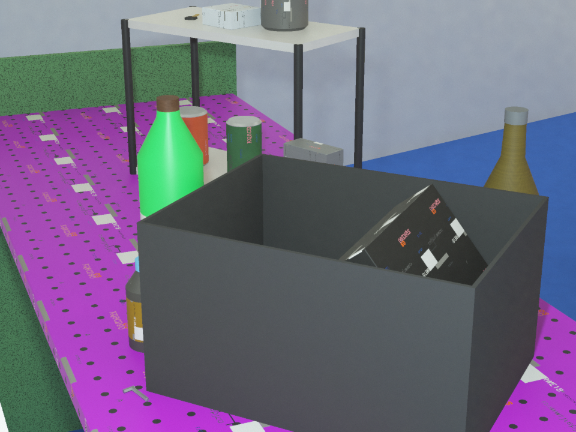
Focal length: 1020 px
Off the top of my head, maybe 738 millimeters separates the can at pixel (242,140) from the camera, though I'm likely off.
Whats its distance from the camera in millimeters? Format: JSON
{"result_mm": 1883}
